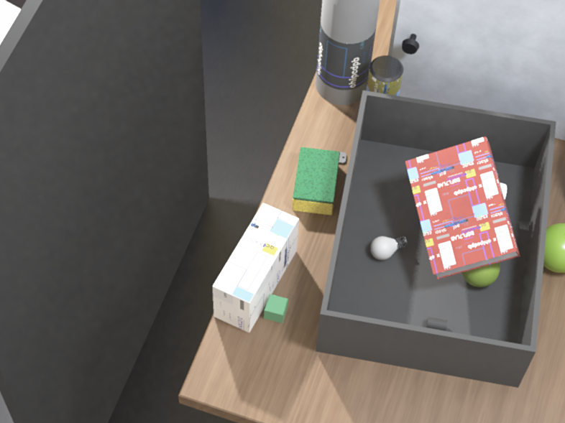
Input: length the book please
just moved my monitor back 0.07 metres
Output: ~0.18 metres
